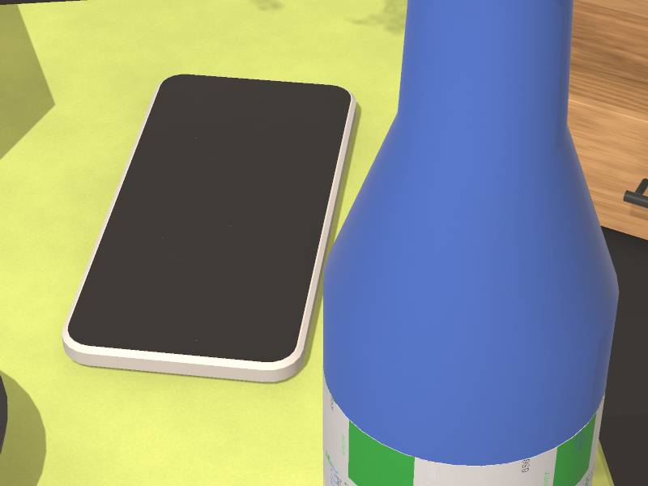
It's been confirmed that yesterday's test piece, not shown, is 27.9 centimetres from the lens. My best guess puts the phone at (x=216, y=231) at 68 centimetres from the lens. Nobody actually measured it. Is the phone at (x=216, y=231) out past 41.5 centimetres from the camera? Yes
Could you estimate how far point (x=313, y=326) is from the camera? About 53.4 centimetres
